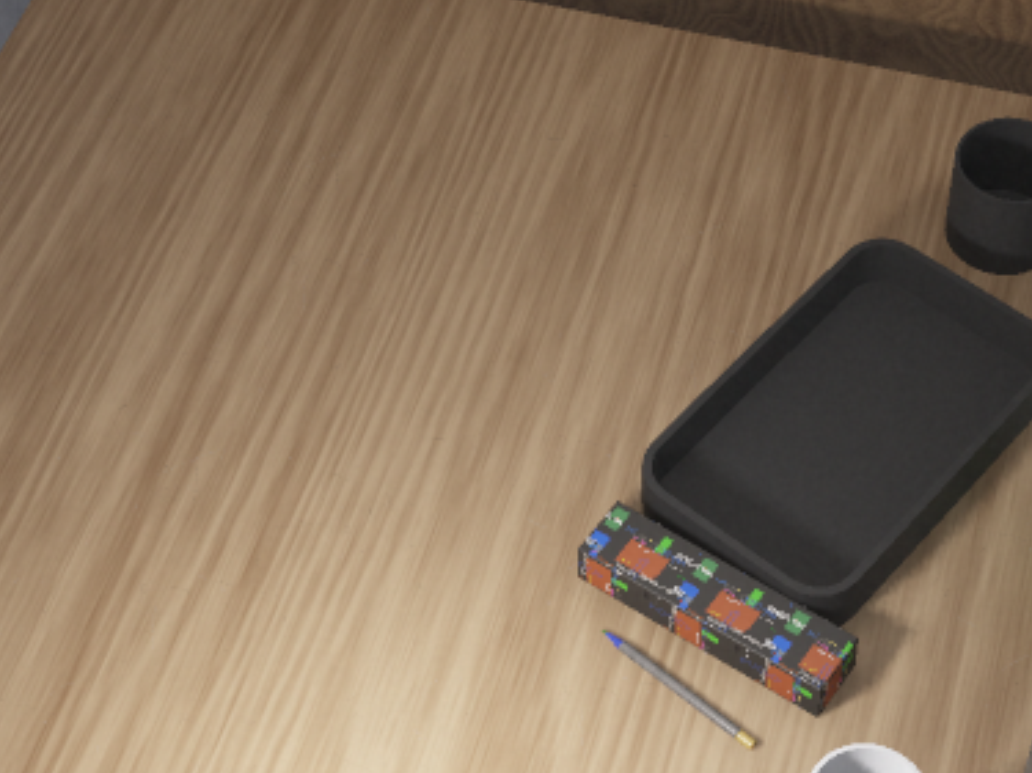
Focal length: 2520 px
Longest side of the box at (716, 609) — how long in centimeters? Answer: 19 centimeters
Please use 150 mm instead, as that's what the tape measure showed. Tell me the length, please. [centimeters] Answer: 15 centimeters
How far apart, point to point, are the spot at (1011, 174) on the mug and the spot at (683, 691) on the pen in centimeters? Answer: 39 centimeters
